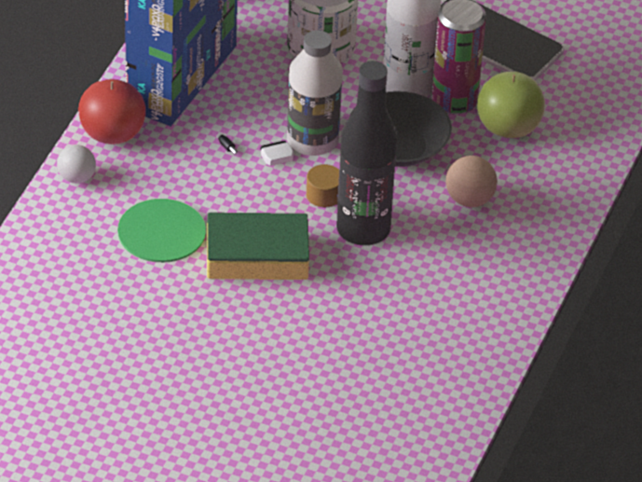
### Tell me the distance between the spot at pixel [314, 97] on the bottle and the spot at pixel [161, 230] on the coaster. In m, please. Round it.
0.2

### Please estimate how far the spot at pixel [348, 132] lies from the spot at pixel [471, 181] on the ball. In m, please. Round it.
0.2

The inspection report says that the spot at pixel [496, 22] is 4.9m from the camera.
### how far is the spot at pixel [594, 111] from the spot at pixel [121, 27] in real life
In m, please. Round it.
1.6

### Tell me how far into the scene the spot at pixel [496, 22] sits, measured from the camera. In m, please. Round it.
4.9

